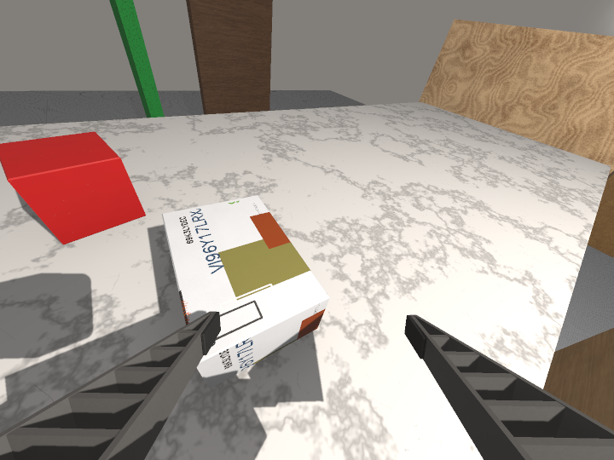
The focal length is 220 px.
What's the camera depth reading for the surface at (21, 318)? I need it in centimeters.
That's 14 centimetres.
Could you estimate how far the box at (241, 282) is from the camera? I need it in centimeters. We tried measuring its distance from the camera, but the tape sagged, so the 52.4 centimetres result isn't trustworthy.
Around 13 centimetres.
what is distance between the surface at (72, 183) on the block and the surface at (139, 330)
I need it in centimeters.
12.1 centimetres or so.
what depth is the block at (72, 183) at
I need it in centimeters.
Close to 16.5 centimetres.
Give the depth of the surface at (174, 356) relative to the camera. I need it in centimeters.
Depth: 7.9 centimetres.
